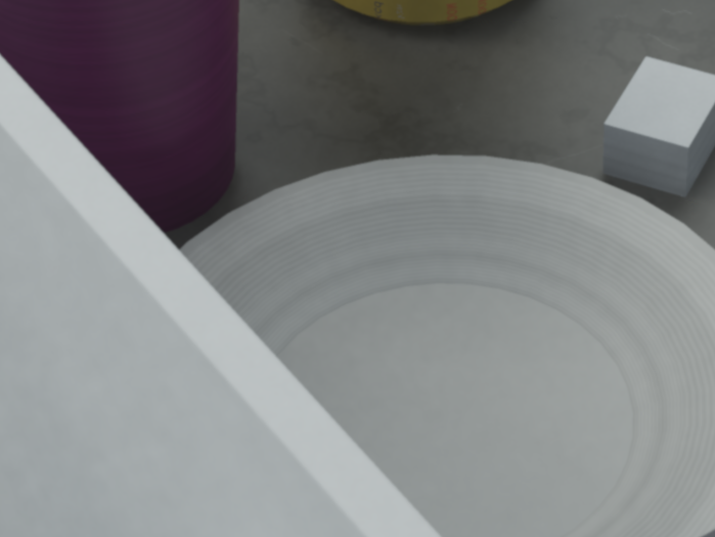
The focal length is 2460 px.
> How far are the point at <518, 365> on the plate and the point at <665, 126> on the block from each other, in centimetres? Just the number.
8.2
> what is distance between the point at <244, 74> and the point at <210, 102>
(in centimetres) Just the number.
6.7
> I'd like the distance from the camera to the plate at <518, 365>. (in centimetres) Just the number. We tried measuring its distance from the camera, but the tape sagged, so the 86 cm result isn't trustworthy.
59.2
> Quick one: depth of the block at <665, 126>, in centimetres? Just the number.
63
